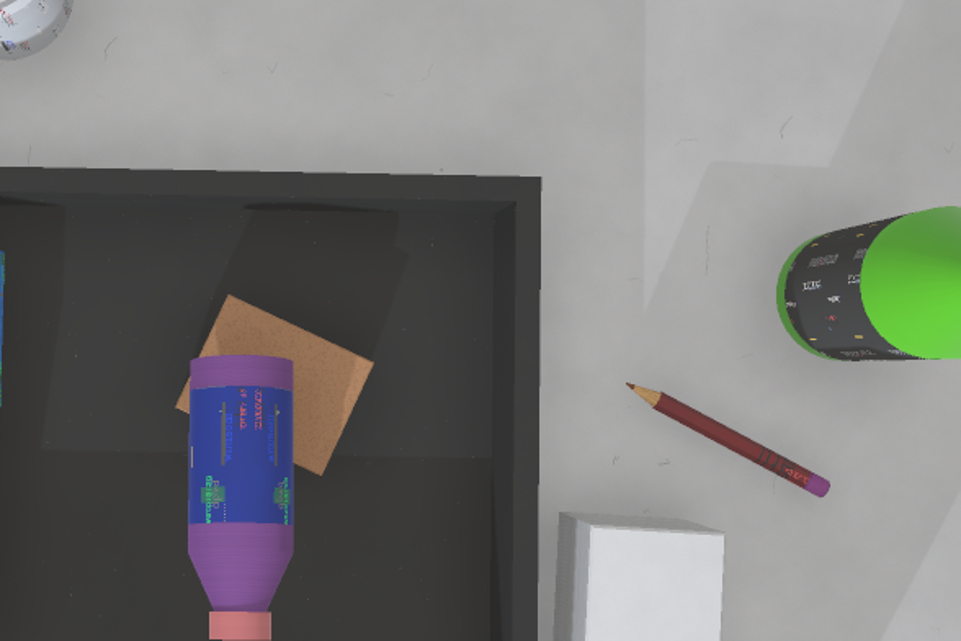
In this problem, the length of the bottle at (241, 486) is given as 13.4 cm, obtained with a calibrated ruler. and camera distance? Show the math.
Actual size = 13.4 cm (your figure)
Endpoints: (241, 355), (241, 638)
Apparent size = 638 - 355 = 283 px
Focal length ≈ 1790 px
Depth = focal length × actual size / apparent size = 1790 × 13.4 / 283 = 84.8 cm
